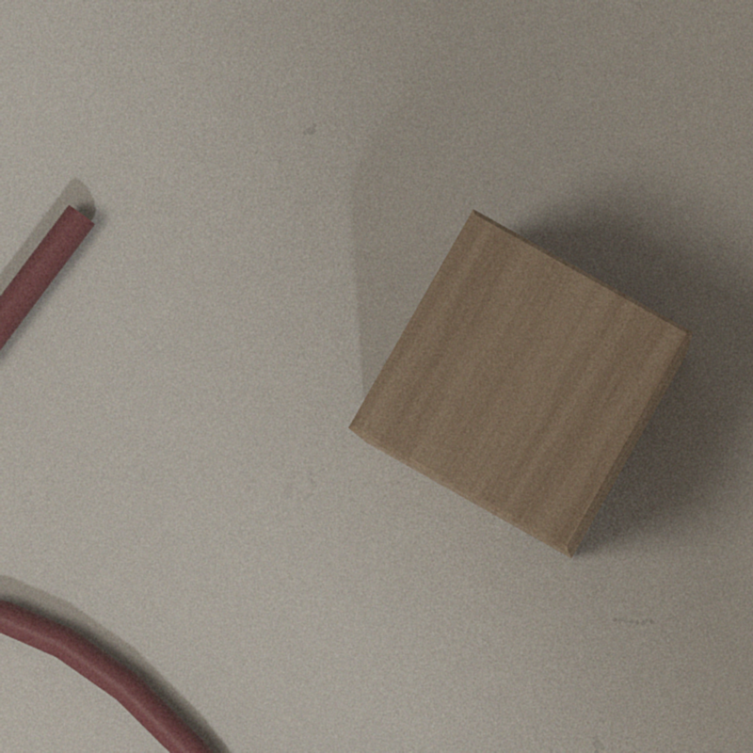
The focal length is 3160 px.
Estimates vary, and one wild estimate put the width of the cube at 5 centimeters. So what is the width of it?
Probably around 3.8 centimeters.
